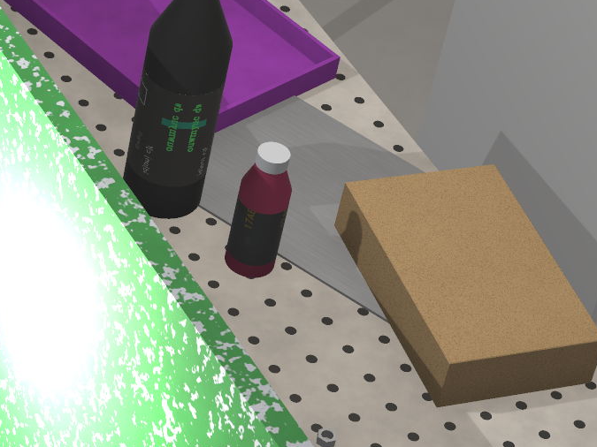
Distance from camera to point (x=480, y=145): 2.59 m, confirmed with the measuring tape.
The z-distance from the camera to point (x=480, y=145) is 2.59 m.
